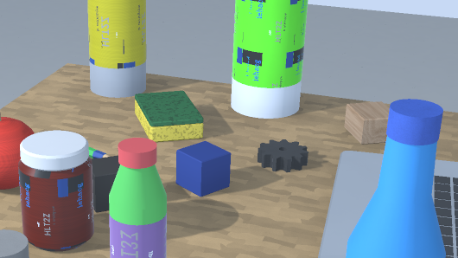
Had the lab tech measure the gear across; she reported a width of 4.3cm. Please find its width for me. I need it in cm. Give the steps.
Physical size = 4.3 cm (given)
There's nothing to calculate: the width is 4.3 cm.
